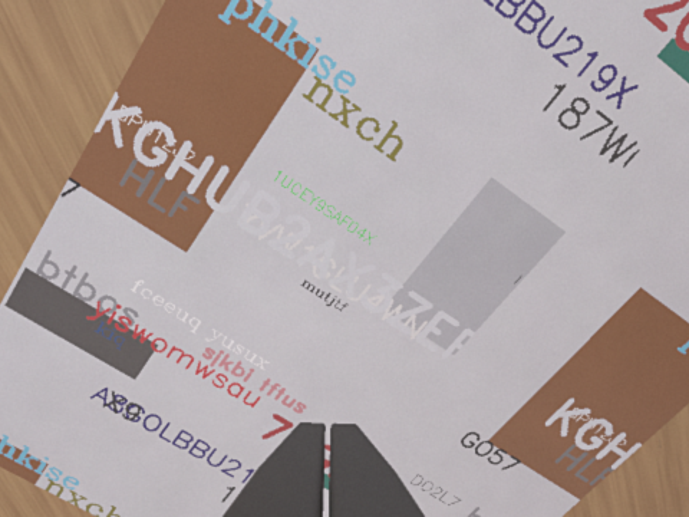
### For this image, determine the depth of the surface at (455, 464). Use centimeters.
~21cm

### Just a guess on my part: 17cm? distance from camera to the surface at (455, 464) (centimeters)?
~21cm

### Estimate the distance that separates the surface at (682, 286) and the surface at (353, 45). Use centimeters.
~13cm

